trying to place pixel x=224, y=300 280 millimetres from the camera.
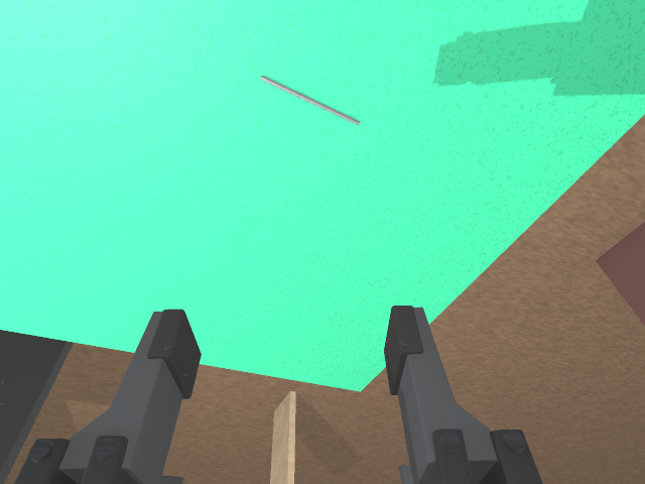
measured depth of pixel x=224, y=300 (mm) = 467
